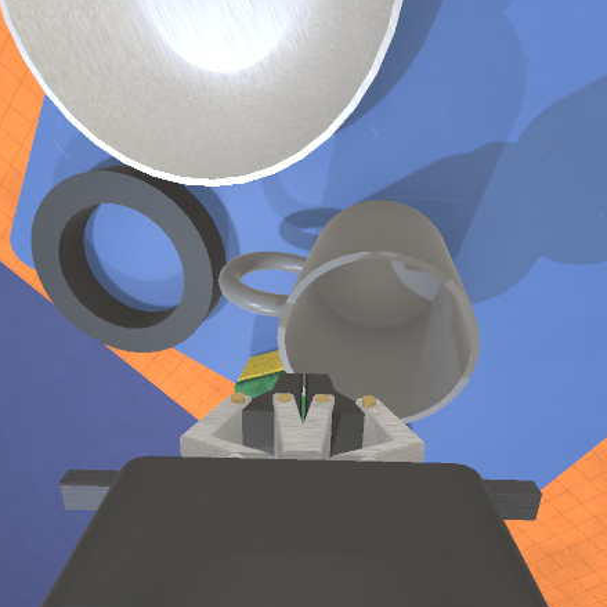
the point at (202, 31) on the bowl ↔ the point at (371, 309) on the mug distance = 0.168 meters.
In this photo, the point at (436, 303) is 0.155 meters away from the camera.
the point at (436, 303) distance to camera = 0.155 meters.
